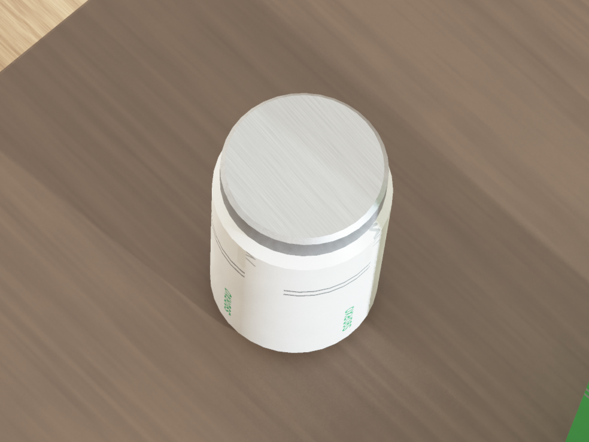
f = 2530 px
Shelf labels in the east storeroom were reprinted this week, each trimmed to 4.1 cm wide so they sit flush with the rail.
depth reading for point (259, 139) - 101.9 cm
